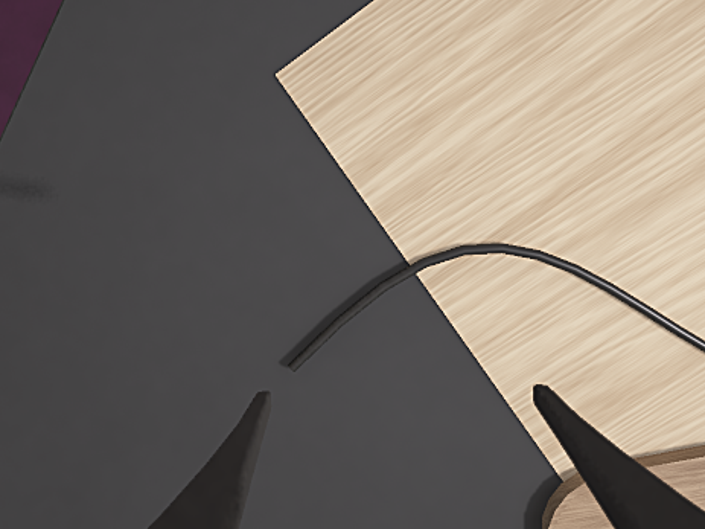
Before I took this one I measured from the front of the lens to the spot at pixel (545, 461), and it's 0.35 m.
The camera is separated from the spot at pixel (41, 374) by 0.336 m.
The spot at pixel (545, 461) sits 0.35 m from the camera.
